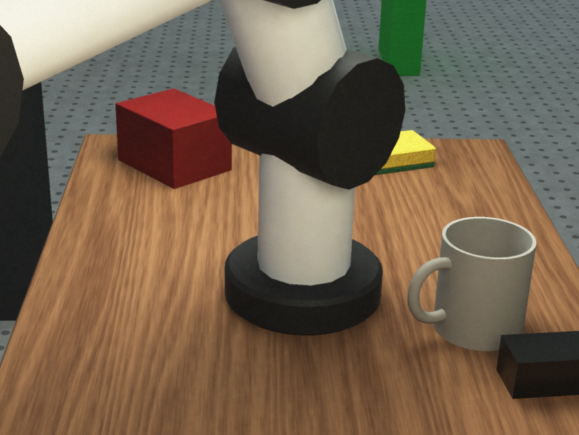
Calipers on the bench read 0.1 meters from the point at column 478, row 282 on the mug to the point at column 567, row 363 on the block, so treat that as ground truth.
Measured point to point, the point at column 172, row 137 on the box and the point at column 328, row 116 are 0.377 meters apart.
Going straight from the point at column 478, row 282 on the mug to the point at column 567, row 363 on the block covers 0.1 meters.
